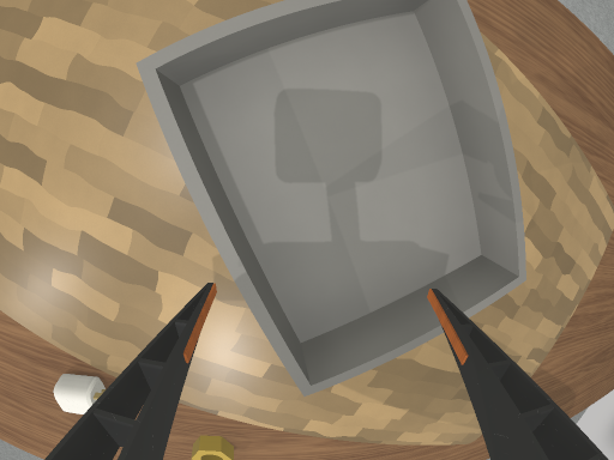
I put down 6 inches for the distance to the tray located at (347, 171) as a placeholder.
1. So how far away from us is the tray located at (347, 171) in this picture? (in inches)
6.5 inches
